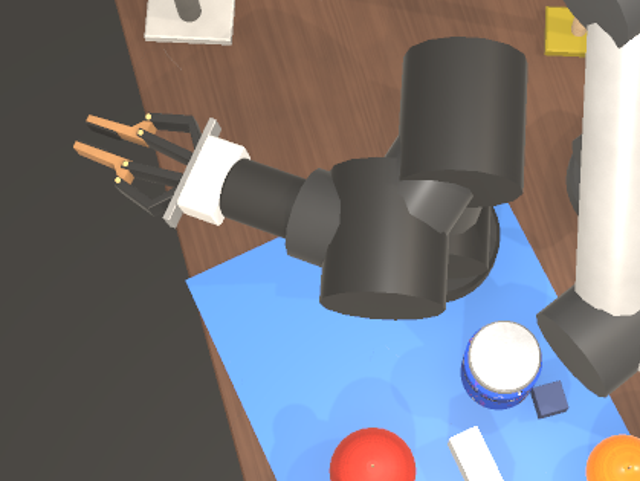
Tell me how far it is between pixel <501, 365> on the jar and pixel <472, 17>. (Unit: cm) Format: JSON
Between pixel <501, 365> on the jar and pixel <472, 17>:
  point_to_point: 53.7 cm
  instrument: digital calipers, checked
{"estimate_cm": 53.7}
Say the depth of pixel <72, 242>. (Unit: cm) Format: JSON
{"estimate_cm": 335.6}
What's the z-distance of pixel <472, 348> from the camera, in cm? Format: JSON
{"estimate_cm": 184.4}
